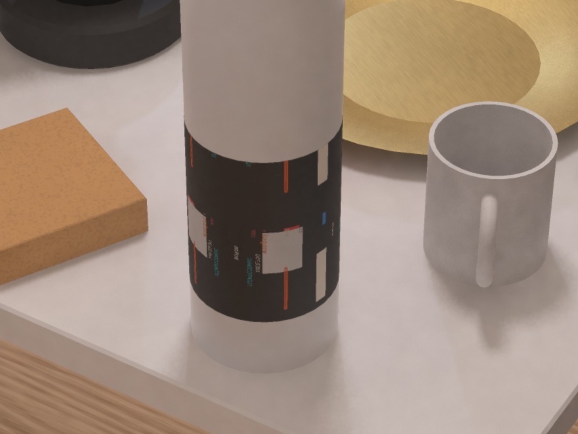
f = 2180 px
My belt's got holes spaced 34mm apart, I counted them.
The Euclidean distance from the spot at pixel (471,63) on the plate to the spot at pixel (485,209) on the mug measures 256mm.
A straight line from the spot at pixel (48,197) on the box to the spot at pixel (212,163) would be 201mm long.
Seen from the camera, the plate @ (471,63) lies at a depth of 1507mm.
